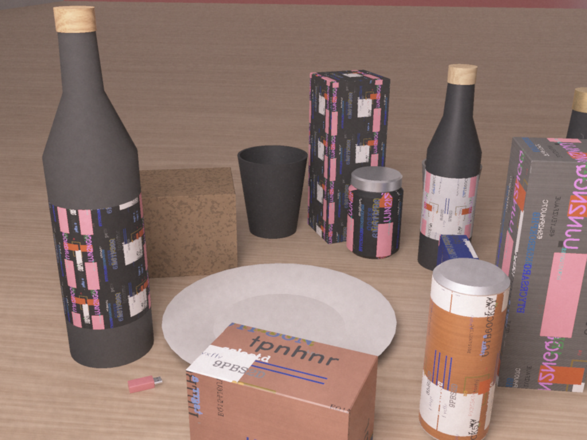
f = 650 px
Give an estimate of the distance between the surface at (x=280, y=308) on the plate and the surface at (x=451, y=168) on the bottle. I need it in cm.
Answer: 24
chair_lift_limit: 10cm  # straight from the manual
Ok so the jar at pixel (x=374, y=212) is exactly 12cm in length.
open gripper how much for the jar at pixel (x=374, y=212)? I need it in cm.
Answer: 7
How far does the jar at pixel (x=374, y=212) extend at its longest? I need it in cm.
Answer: 12
